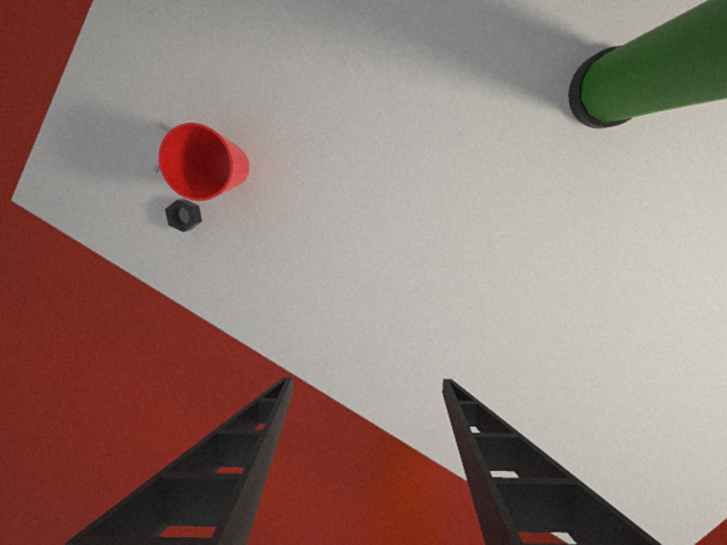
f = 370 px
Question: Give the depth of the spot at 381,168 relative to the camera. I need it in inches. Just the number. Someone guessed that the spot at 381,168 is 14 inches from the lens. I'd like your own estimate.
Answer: 19

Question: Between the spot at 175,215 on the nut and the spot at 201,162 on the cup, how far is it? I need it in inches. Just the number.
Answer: 3

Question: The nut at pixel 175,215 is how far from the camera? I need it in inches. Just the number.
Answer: 20

